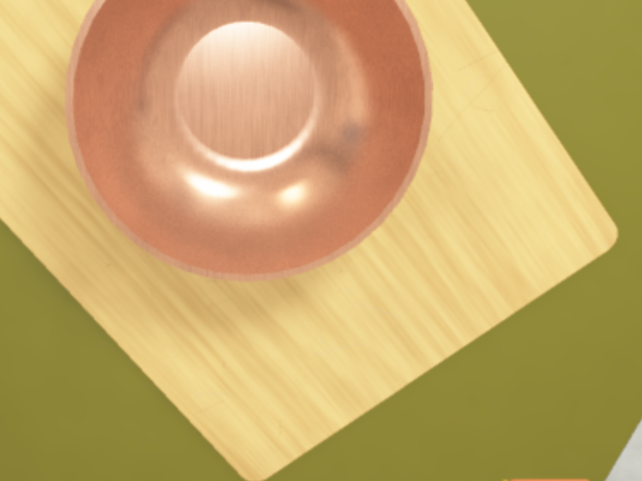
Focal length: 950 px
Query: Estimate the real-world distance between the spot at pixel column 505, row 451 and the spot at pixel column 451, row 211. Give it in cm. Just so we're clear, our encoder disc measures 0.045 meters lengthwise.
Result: roughly 12.9 centimetres
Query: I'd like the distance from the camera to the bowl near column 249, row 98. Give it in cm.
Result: roughly 38.9 centimetres
